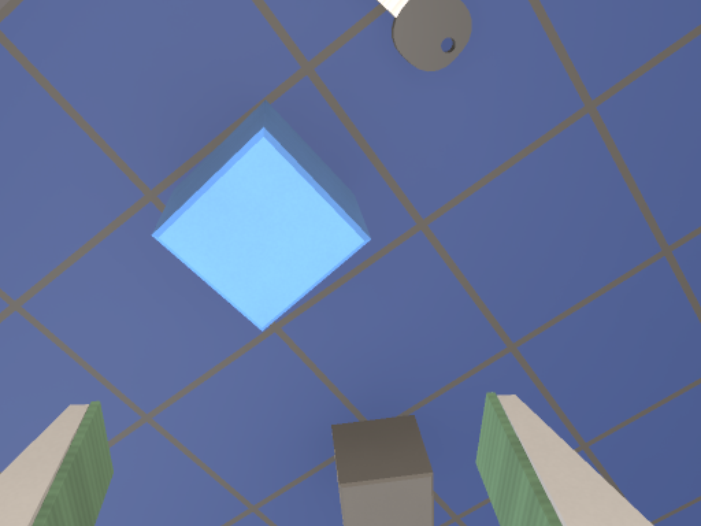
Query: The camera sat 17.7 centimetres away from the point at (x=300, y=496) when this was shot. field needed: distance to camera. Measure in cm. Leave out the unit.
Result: 17.7
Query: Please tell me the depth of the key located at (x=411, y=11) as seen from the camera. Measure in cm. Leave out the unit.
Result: 12.2
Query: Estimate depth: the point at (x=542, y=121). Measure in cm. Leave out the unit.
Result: 13.7
